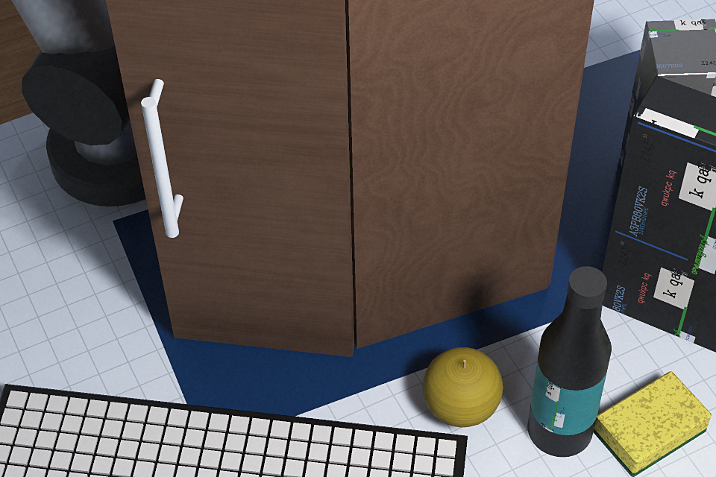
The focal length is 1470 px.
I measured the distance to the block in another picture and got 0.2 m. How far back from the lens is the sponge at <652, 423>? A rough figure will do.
1.3 m

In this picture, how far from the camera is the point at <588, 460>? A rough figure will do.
1.3 m

